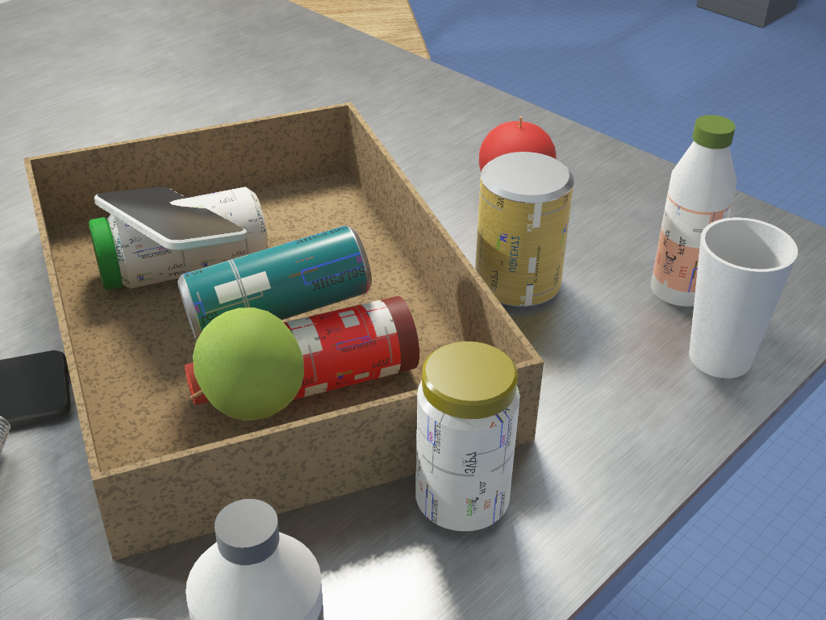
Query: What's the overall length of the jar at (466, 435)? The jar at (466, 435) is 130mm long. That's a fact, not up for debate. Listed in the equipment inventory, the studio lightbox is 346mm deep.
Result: 130mm.
